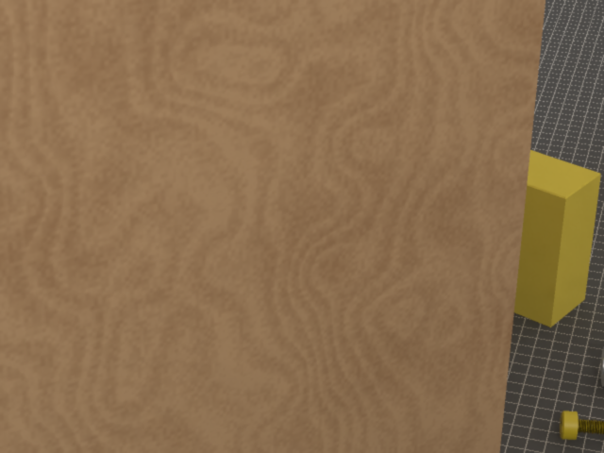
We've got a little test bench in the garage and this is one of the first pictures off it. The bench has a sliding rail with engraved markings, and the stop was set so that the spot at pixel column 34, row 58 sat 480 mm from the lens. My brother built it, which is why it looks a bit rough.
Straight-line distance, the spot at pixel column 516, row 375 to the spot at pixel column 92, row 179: 383 mm.
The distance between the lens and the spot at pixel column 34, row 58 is 480 mm.
